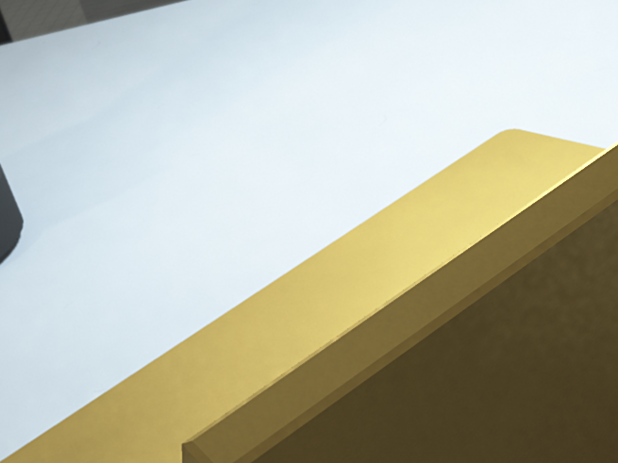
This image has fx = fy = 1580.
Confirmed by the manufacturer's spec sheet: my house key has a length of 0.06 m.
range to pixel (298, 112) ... 0.74 m
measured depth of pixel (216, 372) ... 0.54 m
